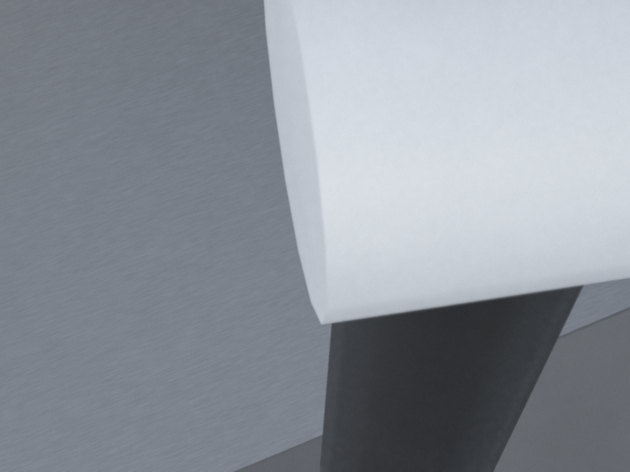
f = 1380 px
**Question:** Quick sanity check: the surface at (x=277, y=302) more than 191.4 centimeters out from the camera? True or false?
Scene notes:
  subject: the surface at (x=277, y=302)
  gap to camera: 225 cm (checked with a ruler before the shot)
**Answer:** True

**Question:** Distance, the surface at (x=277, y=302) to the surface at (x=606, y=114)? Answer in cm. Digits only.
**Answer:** 201.8

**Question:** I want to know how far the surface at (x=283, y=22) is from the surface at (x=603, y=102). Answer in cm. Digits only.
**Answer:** 6.2

